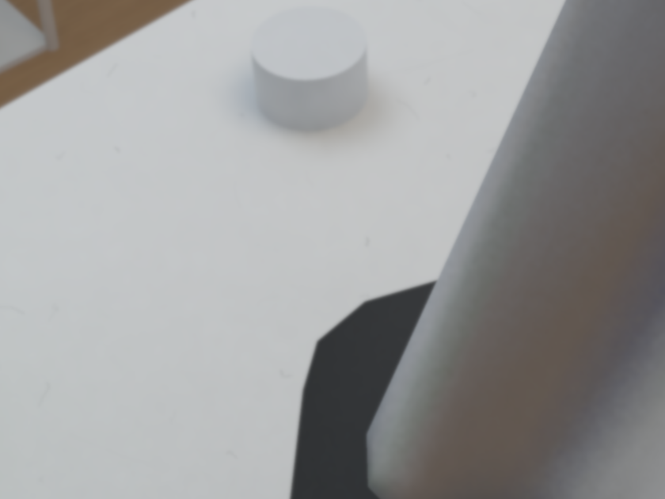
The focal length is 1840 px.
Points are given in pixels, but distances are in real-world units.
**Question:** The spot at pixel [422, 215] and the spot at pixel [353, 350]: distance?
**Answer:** The Euclidean distance from the spot at pixel [422, 215] to the spot at pixel [353, 350] measures 25.2cm.

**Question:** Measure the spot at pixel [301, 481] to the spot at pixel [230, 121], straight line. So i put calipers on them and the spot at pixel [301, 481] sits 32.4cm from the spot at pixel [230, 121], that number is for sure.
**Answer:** The segment joining the spot at pixel [301, 481] and the spot at pixel [230, 121] has a length of 32.4cm.

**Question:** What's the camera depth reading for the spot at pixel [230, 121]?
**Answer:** The camera is separated from the spot at pixel [230, 121] by 77.2cm.

